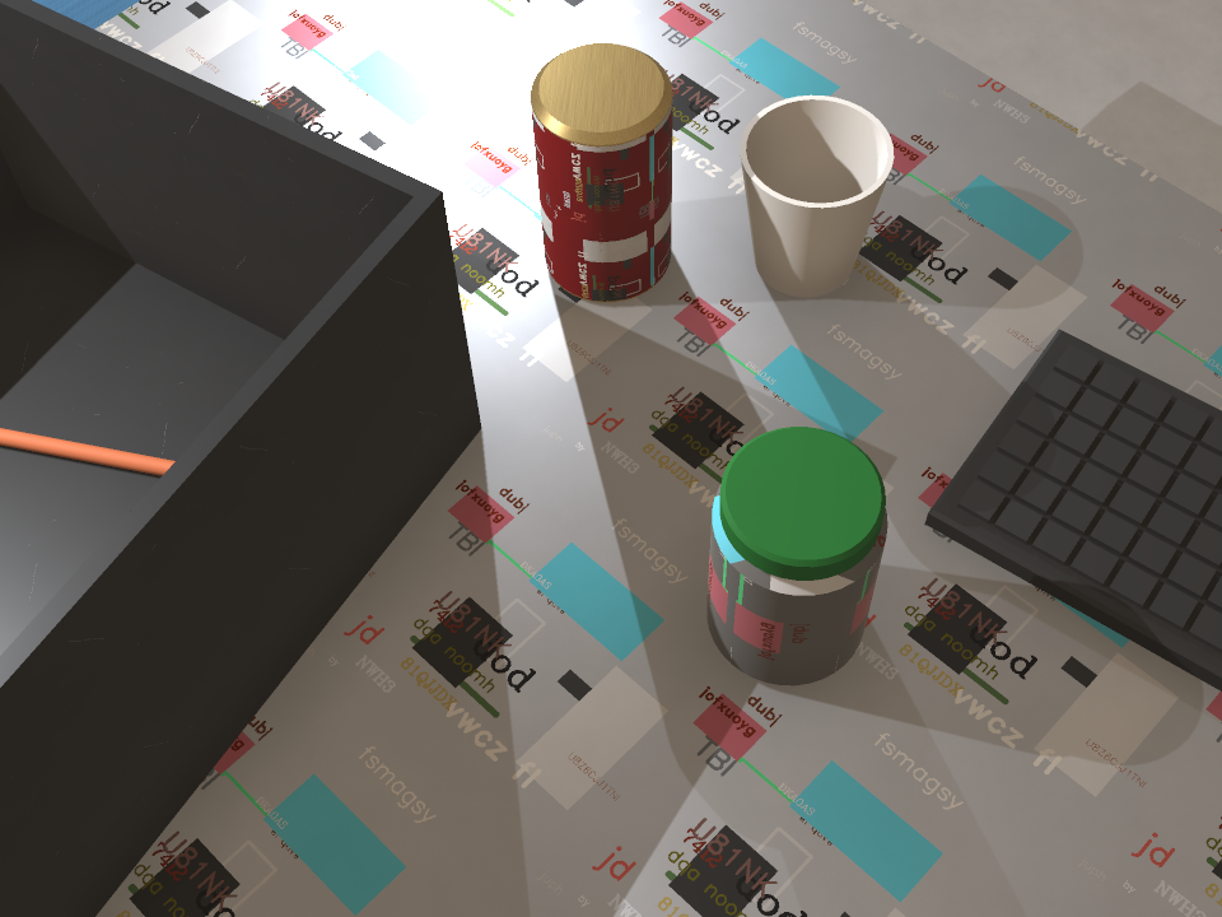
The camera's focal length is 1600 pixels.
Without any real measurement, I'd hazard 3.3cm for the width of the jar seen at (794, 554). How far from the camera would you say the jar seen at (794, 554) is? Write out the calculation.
True size ≈ 6.7 cm
Edge pixels: (711, 536), (876, 574)
Size in the image = √((876 - 711)² + (574 - 536)²) = 169 px
Depth = focal length · true size / size in the image = 1600 · 6.7 / 169 = 63.4 cm
